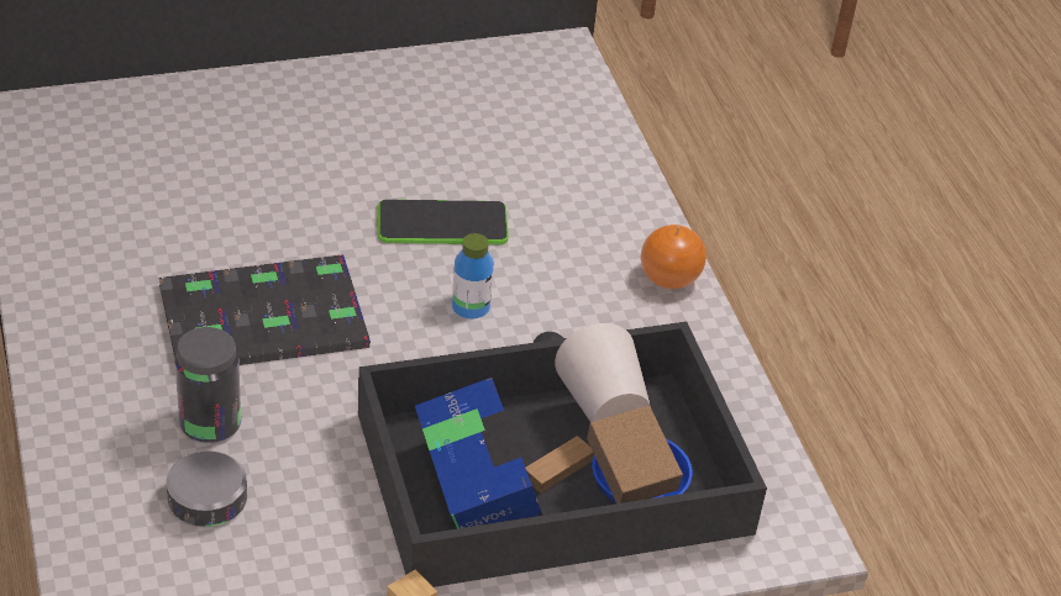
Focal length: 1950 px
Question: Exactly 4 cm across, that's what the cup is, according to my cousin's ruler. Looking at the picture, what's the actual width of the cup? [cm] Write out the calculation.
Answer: Real size = 4.0 cm (as stated)
No estimate is needed, so the answer is 4.0 cm.
